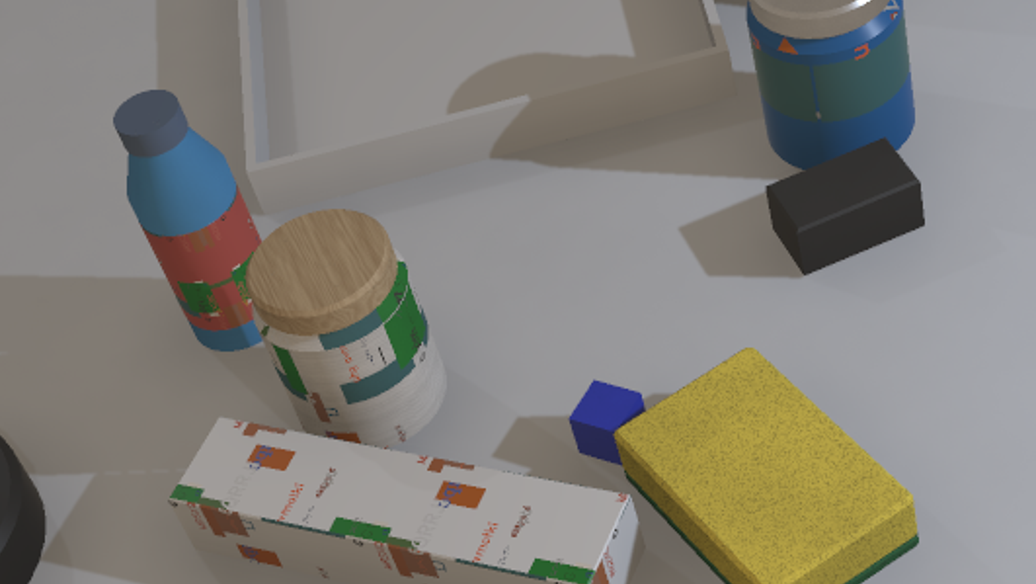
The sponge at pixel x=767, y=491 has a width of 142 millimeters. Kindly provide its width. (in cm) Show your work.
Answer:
Physical size ≈ 14.2 cm (your figure)
Answer: 14.2 cm
